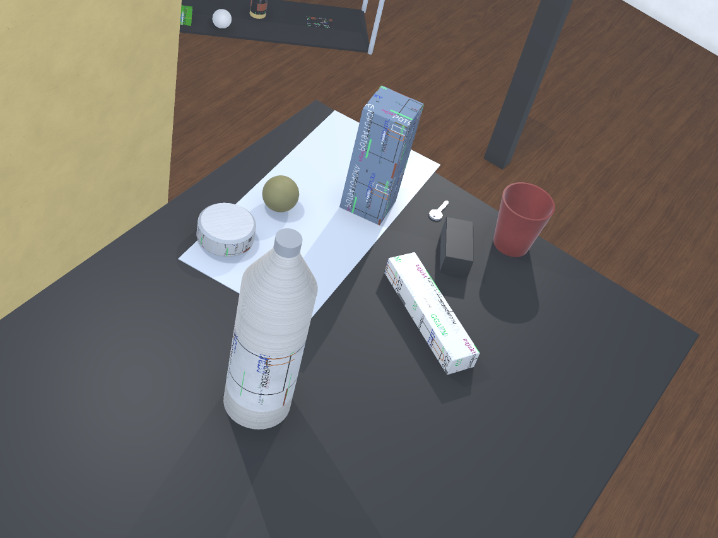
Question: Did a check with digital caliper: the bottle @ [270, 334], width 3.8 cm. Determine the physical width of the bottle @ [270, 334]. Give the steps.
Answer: Actual size ≈ 3.8 cm (as stated)
Answer: 3.8 cm
